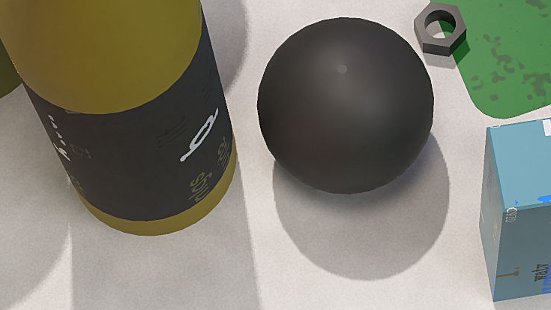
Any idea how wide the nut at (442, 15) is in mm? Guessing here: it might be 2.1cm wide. I'd say 18 millimeters.
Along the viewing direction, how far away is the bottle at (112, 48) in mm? It's 499 millimeters away.
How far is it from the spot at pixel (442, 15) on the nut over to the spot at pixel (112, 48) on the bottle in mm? My estimate is 174 millimeters.
